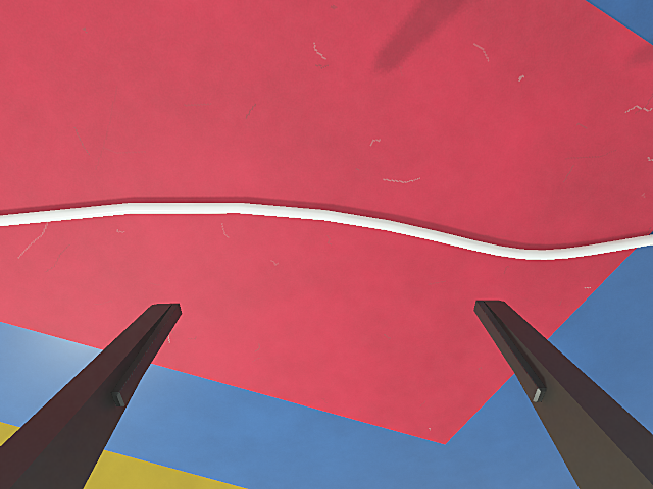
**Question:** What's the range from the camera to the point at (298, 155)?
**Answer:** Its depth is about 16.8 cm.

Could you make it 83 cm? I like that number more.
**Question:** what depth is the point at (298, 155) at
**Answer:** About 16.8 cm.

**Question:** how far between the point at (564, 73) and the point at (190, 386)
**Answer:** 29.5 cm

